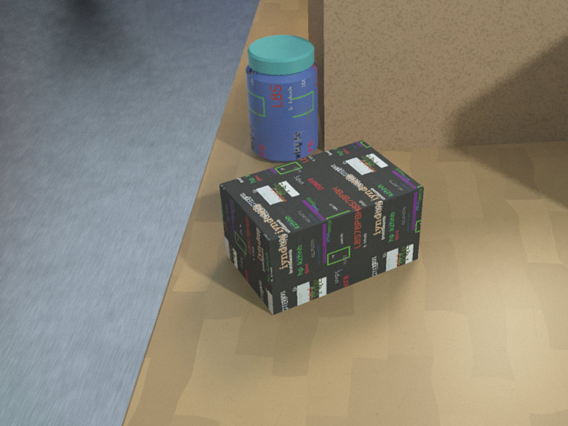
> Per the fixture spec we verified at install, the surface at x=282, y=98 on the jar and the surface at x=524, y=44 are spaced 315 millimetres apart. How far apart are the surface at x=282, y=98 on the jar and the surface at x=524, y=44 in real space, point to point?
315 millimetres
